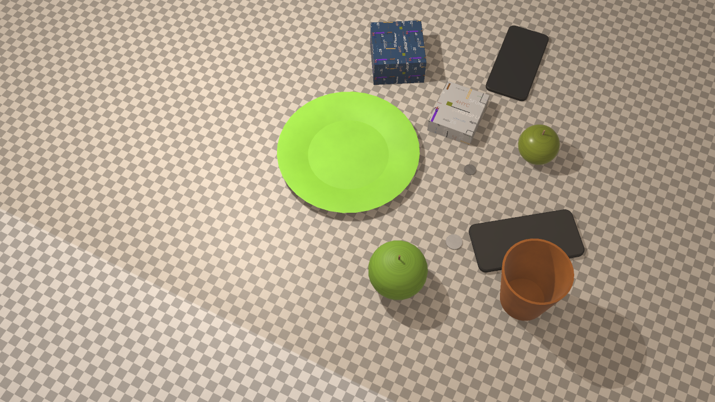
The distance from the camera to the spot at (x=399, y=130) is 1164 mm.
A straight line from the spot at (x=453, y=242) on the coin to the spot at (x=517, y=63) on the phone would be 345 mm long.
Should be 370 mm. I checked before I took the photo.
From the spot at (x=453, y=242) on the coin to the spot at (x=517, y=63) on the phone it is 370 mm.
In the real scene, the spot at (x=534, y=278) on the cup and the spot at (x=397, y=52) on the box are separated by 444 mm, point to point.
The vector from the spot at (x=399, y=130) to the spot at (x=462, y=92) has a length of 127 mm.
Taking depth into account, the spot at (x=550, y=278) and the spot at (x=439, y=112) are 336 mm apart.
